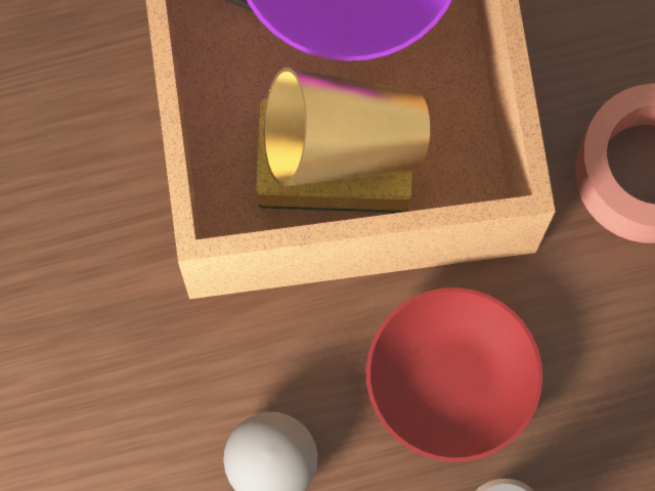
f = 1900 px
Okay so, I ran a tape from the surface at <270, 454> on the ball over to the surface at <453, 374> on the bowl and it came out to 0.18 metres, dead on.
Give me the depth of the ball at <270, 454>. 1.47 metres
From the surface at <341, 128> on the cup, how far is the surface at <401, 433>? 0.25 metres
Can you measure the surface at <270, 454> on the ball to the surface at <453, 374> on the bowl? 0.18 metres
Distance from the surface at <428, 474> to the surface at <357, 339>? 0.13 metres
